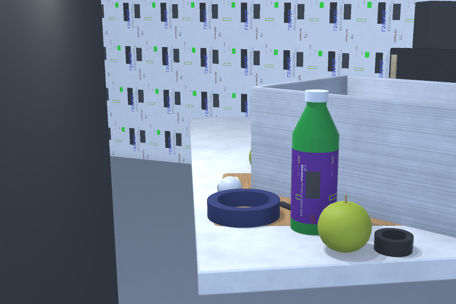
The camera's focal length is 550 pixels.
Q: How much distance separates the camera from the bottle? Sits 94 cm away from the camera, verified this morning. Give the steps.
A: Depth = 94.0 cm (from the question)
There's nothing to calculate: the depth is 94.0 cm.
